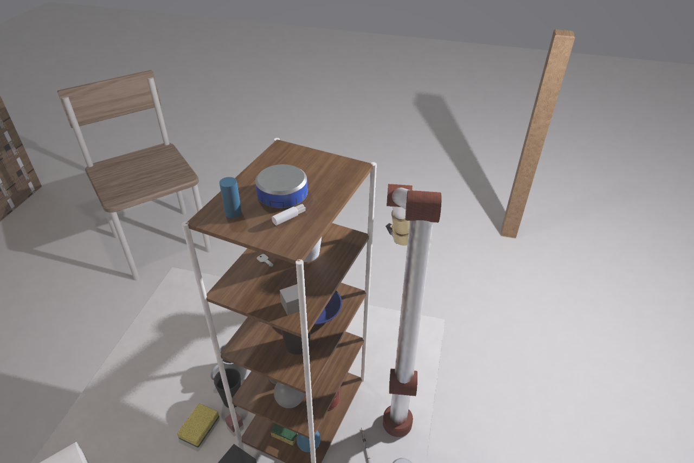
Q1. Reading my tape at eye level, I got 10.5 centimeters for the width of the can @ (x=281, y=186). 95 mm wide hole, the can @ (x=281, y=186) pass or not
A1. No.

